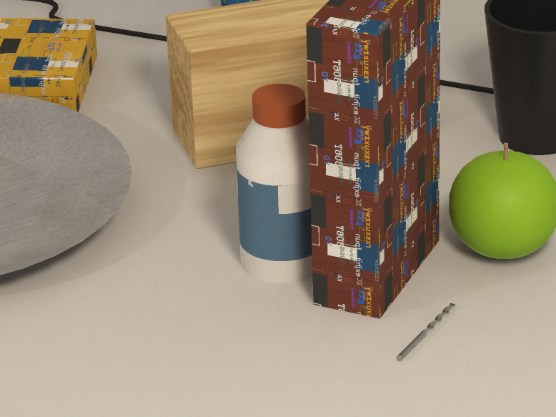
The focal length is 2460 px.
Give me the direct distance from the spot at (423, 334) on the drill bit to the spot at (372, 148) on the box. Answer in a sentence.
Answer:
The segment joining the spot at (423, 334) on the drill bit and the spot at (372, 148) on the box has a length of 0.11 m.
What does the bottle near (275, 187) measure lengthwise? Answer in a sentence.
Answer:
The true length of the bottle near (275, 187), not its pixel size, is 0.12 m.
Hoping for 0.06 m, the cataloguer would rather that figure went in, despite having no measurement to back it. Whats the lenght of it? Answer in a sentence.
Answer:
The overall length of the bottle near (275, 187) works out to 0.12 m.
